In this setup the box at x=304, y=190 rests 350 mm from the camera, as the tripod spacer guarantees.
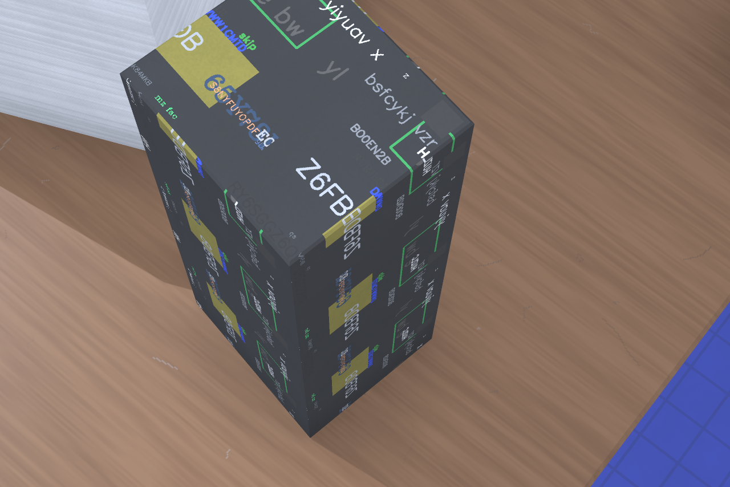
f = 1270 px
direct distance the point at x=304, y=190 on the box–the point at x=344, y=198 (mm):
11
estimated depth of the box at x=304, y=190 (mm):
350
